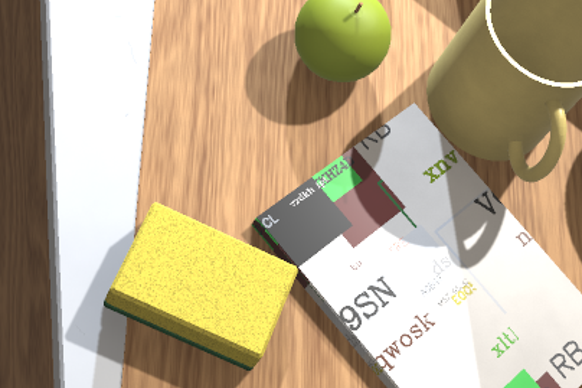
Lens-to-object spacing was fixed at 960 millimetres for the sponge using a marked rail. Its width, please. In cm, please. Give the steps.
Depth ≈ 96.0 cm (given)
Endpoints: (178, 339), (225, 234)
Size in the image = √((225 - 178)² + (339 - 234)²) = 115 px
Focal length ≈ 1430 px
Actual size = depth × size in the image / focal length = 96.0 × 115 / 1430 = 7.7 cm
